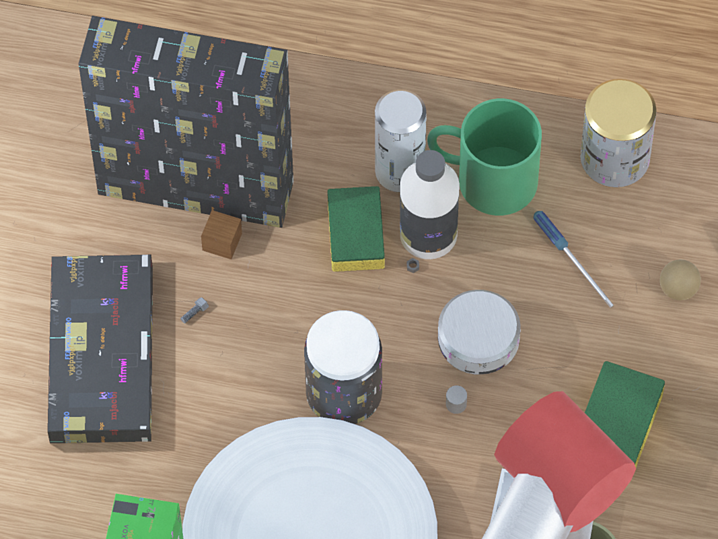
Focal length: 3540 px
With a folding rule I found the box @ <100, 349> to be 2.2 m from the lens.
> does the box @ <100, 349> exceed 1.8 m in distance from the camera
yes
